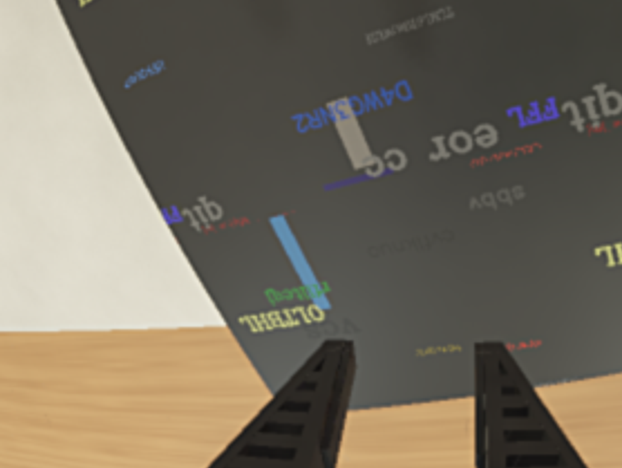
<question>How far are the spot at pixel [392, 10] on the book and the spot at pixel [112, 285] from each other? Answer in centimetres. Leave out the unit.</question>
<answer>16.9</answer>
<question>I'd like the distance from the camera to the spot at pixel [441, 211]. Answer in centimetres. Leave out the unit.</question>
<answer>15.9</answer>
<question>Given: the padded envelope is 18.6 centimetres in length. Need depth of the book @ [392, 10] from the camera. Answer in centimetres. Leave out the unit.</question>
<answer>13.6</answer>
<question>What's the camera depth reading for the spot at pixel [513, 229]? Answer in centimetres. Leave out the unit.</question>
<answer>15.5</answer>
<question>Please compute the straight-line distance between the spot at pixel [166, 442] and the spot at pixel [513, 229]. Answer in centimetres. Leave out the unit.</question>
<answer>22.6</answer>
